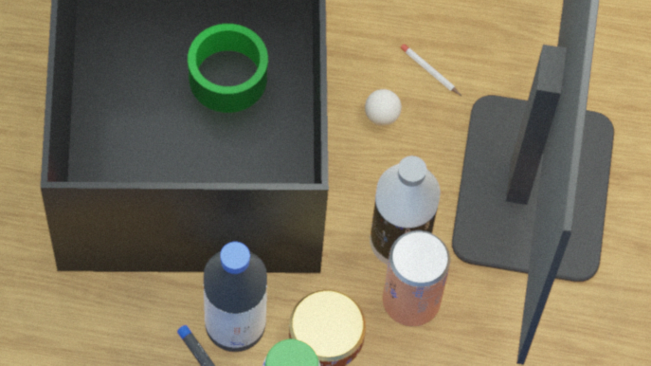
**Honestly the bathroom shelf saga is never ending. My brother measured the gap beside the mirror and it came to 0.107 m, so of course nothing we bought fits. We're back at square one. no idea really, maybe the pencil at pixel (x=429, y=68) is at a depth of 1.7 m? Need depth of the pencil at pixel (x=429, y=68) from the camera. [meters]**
2.38

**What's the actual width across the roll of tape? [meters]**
0.09

